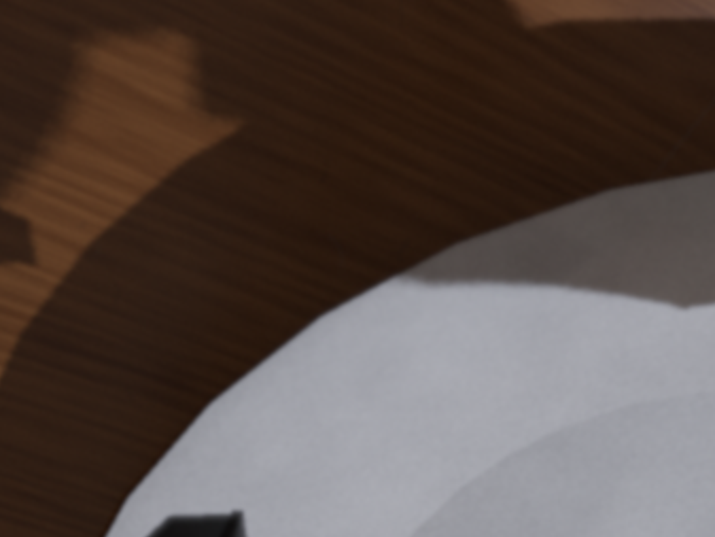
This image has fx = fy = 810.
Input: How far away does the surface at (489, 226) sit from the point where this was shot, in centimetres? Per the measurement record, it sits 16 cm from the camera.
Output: 16 cm
